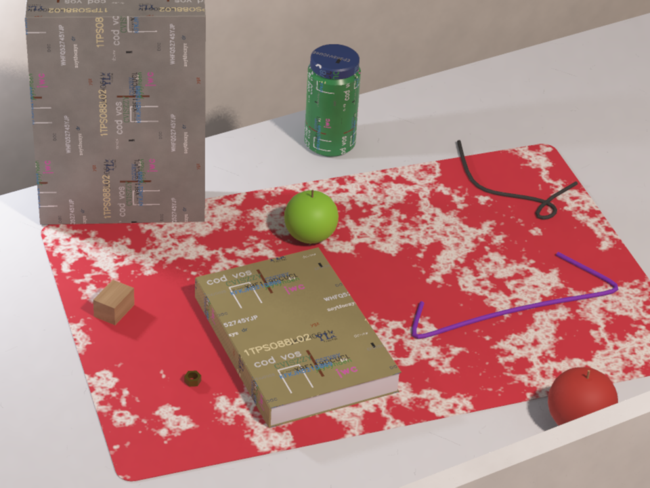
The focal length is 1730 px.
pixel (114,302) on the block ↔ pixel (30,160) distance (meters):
0.47
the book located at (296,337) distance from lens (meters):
1.87
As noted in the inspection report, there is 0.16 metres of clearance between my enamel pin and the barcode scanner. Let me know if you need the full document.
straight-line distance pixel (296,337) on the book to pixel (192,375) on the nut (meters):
0.12
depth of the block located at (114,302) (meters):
1.91
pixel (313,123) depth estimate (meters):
2.15
